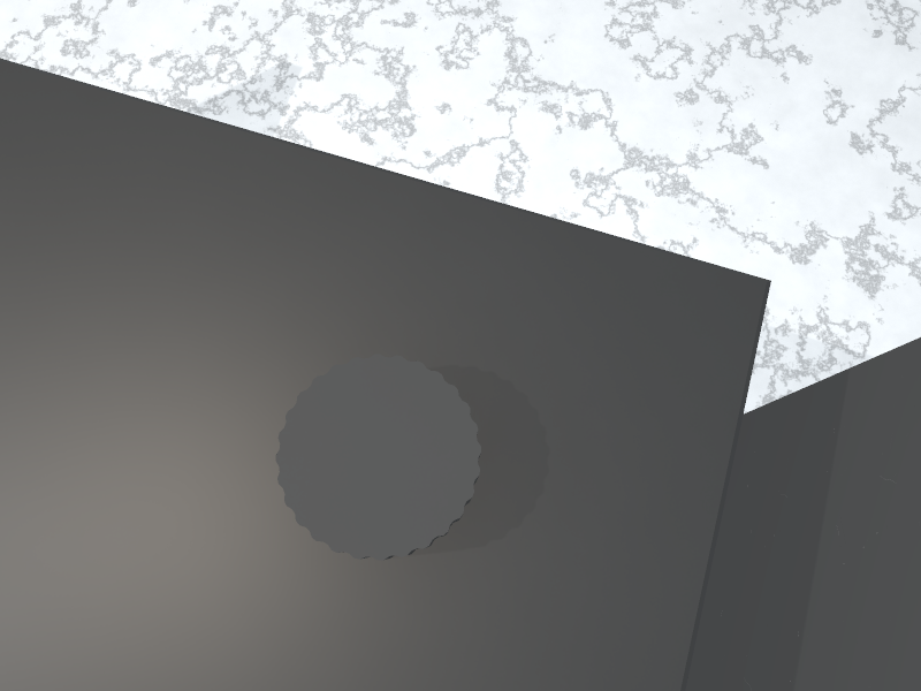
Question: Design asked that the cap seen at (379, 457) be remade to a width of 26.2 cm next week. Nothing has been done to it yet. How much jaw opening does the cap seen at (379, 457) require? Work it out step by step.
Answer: Distance from the camera ≈ 19.5 cm
Opposite edges: (278, 451), (477, 463)
Span in the image = sqrt((477 - 278)^2 + (463 - 451)^2) = 199 px
Focal length ≈ 730 px
Actual span = distance from the camera * span in the image / focal length = 19.5 * 199 / 730 = 5.3 cm
